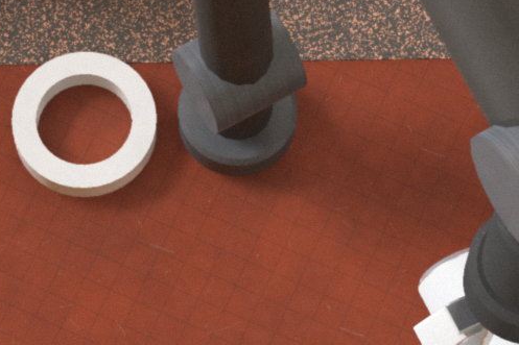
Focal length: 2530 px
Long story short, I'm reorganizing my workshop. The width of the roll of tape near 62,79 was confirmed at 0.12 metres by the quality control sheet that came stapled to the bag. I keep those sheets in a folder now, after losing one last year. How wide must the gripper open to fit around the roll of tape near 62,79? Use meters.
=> 0.12
